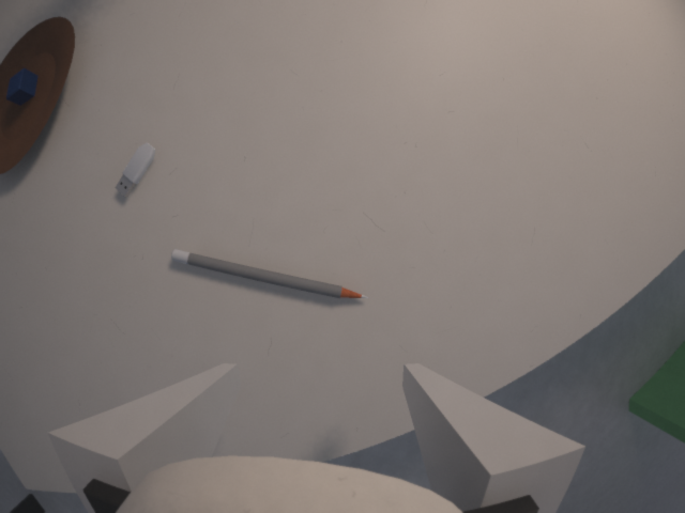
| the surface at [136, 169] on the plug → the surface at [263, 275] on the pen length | 12 cm |
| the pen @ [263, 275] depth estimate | 19 cm |
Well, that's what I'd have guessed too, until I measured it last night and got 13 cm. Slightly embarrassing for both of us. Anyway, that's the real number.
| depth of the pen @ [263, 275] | 13 cm |
